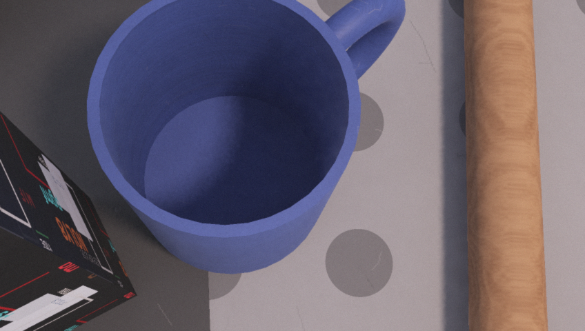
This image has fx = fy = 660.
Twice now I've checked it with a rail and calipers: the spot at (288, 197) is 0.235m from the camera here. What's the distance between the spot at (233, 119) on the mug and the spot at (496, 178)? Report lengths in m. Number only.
0.094
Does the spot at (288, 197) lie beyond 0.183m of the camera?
Yes.
